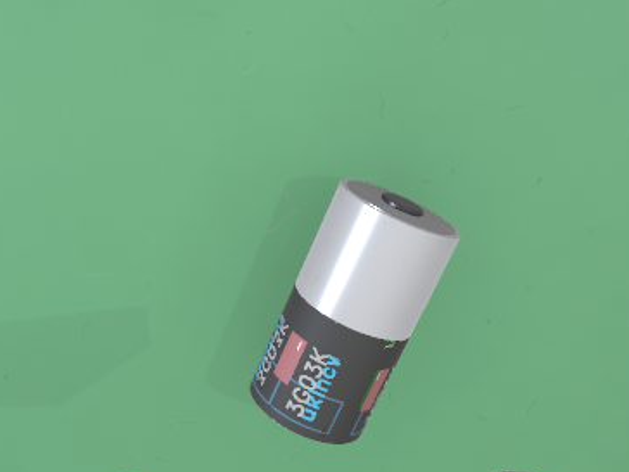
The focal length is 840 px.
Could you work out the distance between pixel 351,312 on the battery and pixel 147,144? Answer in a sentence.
The 3D distance between pixel 351,312 on the battery and pixel 147,144 comes to 71 mm.

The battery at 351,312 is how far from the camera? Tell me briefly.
The battery at 351,312 is at a depth of 200 mm.

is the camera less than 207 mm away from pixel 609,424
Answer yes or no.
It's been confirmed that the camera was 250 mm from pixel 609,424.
No

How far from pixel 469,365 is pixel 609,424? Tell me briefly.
From pixel 609,424 to pixel 469,365 it is 48 mm.

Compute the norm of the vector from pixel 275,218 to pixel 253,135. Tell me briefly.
Pixel 275,218 and pixel 253,135 are 23 mm apart.

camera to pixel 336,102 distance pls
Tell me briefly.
Pixel 336,102 has a depth from the camera of 223 mm.

